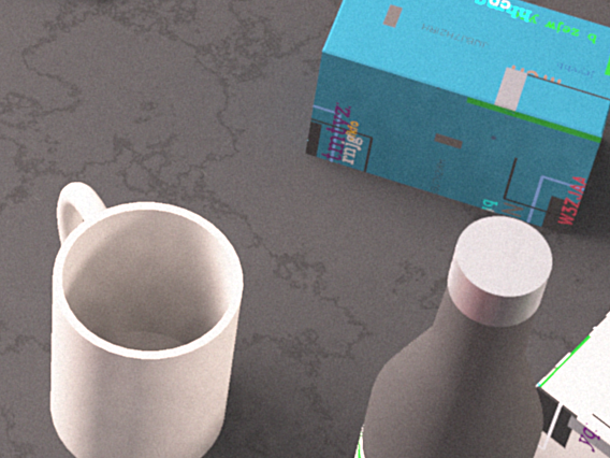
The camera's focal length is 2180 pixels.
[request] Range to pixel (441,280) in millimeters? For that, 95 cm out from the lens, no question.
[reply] 950 mm
